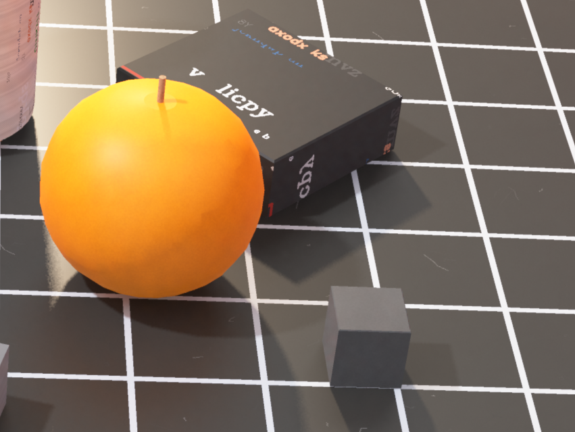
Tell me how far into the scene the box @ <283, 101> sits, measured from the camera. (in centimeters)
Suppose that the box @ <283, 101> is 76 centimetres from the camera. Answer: 76 centimetres
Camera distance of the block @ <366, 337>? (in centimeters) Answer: 67 centimetres
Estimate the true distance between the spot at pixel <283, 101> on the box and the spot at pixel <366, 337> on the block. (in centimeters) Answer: 11.6 centimetres
